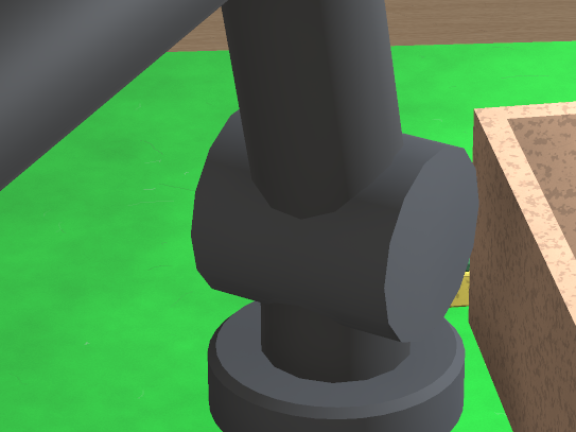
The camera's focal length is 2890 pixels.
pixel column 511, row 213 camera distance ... 1.34 meters.
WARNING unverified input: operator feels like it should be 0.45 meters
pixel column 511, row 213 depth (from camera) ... 1.34 meters.
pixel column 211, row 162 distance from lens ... 1.33 meters.
